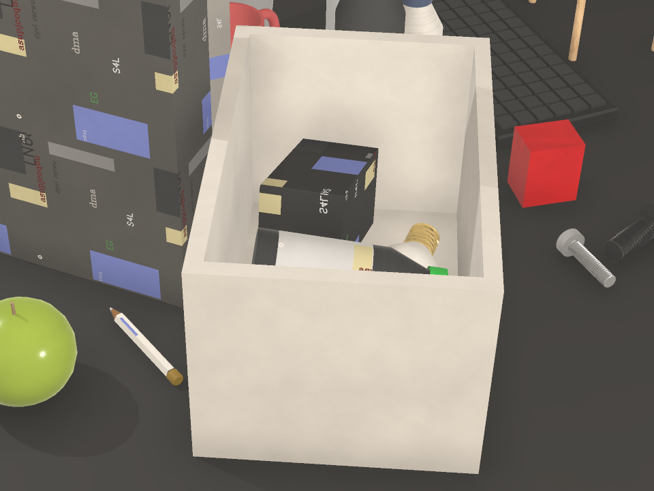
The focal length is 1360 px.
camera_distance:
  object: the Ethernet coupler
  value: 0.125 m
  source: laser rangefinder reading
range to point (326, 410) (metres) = 0.915
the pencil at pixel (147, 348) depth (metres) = 1.023
